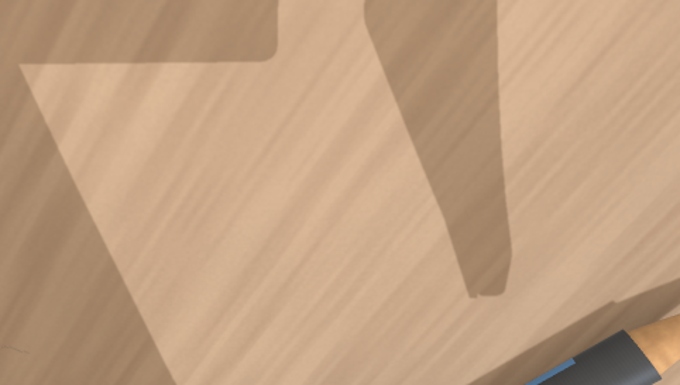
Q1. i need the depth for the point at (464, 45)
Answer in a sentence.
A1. The camera is separated from the point at (464, 45) by 9.3 cm.

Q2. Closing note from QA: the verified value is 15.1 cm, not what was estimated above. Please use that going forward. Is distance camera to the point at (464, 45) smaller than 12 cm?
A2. No

